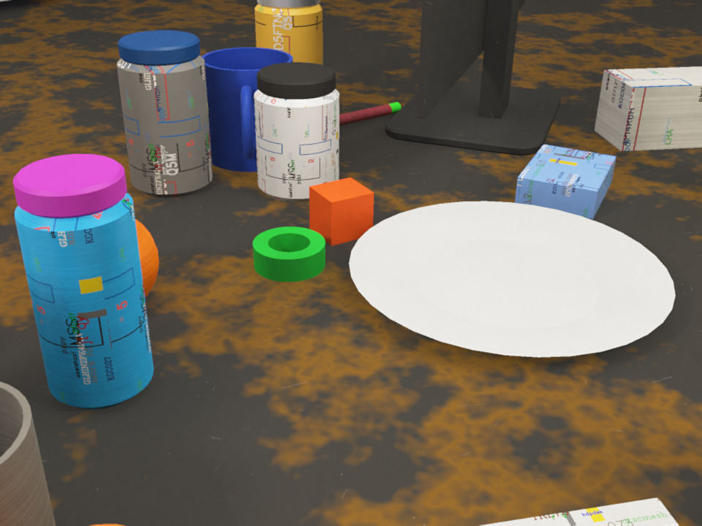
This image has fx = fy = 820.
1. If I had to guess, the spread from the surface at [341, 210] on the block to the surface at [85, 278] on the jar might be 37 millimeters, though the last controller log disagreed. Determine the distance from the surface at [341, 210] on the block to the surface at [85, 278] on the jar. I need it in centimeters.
26.2 cm.
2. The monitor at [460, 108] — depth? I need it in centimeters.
94.5 cm.
